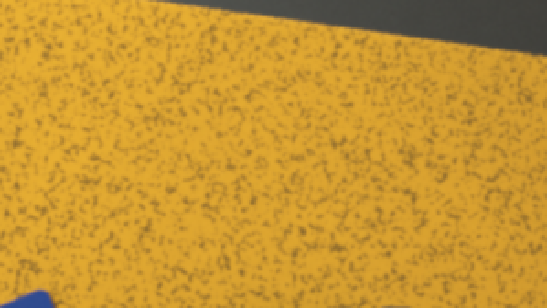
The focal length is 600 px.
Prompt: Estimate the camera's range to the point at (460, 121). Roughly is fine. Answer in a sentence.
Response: In camera coordinates, the point at (460, 121) has a depth of 0.23 meters.

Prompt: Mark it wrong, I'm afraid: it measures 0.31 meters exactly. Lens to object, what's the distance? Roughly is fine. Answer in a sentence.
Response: The z-distance from the camera to the point at (460, 121) is 0.31 meters.

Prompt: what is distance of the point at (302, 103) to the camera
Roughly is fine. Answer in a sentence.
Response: The point at (302, 103) sits 0.3 meters from the camera.

